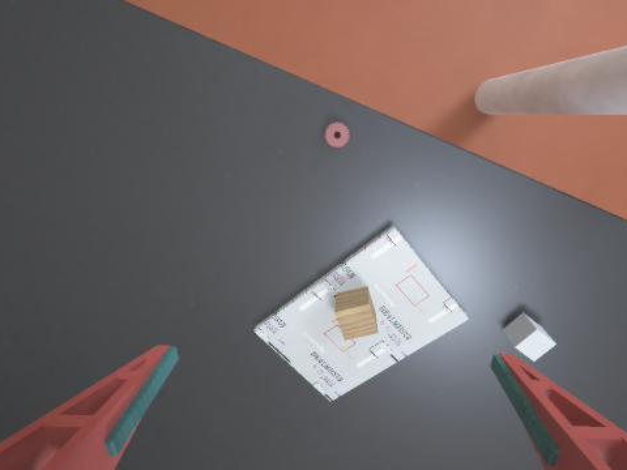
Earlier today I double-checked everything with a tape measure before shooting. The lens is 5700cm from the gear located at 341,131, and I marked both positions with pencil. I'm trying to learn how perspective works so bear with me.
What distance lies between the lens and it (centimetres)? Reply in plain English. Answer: That 5700cm doesn't fit this picture. I'd estimate 30.5cm.
